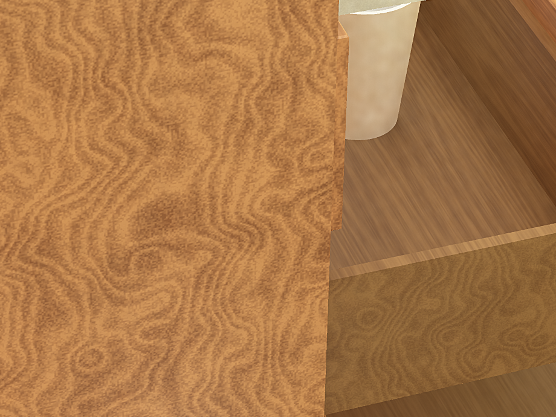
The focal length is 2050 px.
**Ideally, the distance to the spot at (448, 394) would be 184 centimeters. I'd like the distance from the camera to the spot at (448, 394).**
~139.5 centimeters.

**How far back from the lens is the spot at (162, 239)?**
~102.9 centimeters.

